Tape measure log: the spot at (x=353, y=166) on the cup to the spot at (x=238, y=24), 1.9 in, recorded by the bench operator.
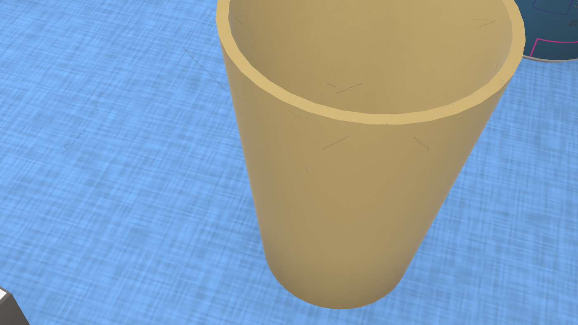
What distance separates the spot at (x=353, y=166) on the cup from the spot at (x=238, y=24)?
1.9 in
